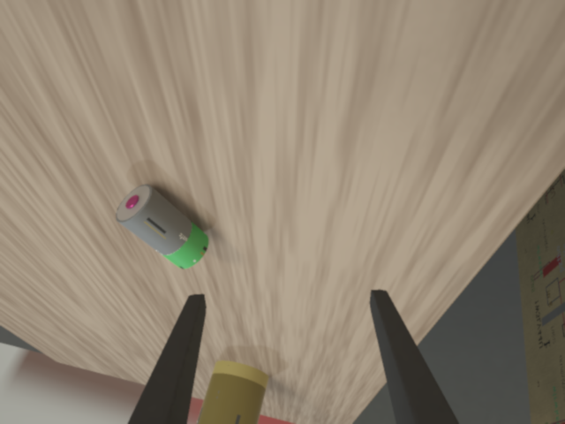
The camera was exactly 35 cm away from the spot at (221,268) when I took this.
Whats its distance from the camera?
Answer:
35 cm, going by the figure you gave.
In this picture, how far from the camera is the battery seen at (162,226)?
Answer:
Depth: 27 cm.
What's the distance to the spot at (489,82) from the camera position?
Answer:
Depth: 16 cm.
